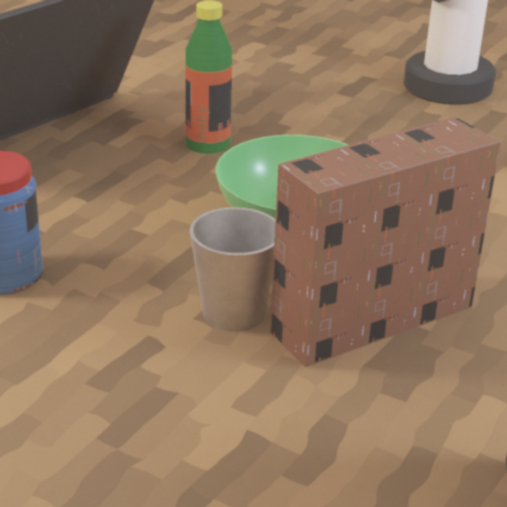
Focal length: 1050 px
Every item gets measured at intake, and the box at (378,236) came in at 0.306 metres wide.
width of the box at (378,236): 0.306 metres
